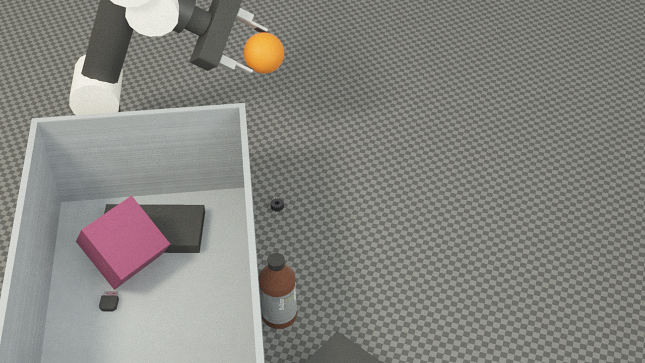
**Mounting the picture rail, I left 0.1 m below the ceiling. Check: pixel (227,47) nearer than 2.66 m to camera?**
Yep

